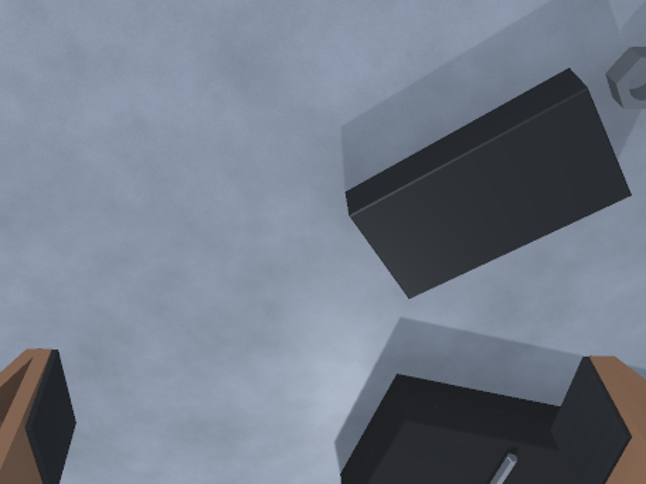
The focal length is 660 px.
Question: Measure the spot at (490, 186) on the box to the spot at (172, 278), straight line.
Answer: about 19.3 cm

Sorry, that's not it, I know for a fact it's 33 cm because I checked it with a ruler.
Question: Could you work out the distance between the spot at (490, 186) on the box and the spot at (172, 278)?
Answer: 33 cm

